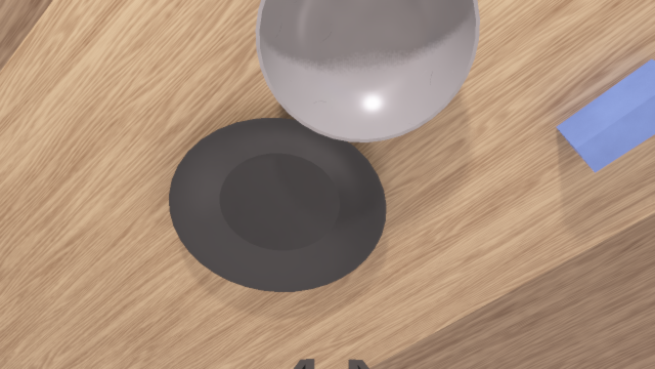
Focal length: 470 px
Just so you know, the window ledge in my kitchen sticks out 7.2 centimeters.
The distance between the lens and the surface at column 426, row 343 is 177.4 centimeters.
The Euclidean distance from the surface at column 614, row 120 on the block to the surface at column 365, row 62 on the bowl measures 22.1 centimeters.
